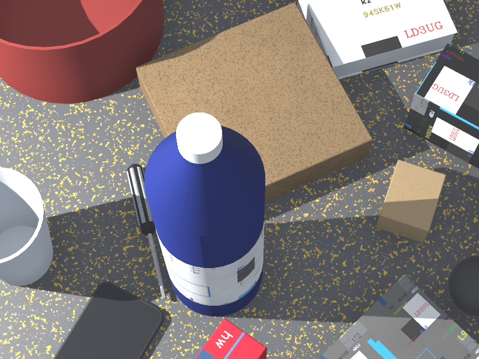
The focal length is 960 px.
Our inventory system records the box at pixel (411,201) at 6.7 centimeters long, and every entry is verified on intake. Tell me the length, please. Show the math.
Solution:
True size: about 6.7 cm (your figure)
There's nothing to calculate: the length is 6.7 cm.
